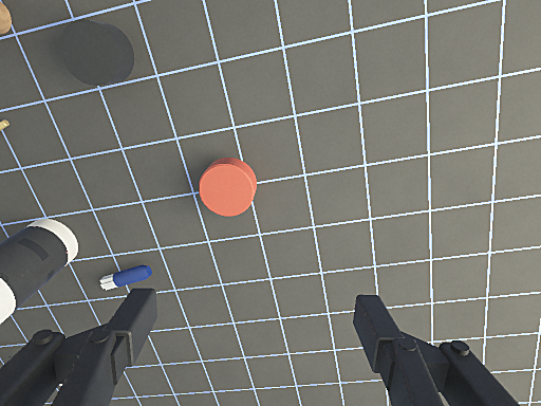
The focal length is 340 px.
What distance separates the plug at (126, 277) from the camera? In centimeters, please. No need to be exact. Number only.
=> 32
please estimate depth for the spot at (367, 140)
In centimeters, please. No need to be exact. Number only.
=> 26
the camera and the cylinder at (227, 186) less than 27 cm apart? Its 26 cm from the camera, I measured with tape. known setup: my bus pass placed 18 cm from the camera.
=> yes
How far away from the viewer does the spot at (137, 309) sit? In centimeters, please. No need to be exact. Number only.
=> 10
